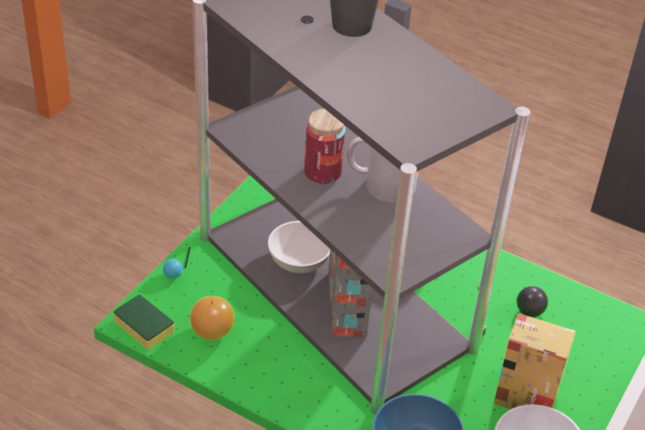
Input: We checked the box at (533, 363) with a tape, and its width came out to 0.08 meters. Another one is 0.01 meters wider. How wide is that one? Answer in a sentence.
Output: It works out to 0.09 meters.
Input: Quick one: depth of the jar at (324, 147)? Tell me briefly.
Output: 1.58 meters from the camera.
